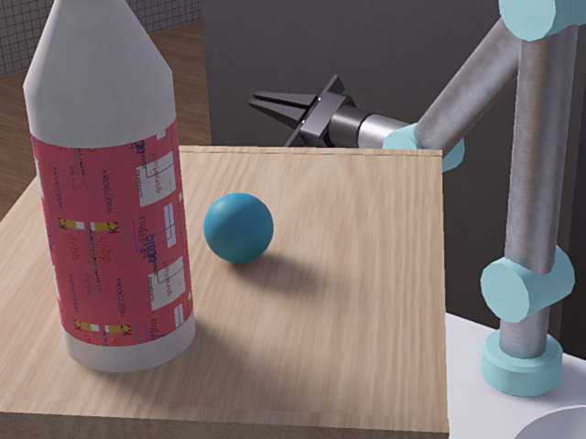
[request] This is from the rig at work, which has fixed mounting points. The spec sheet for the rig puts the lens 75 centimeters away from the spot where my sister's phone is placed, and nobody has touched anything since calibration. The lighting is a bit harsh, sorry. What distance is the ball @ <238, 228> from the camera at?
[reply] 57 centimeters from the camera.
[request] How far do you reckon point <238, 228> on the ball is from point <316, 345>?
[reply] They're about 9 centimeters apart.
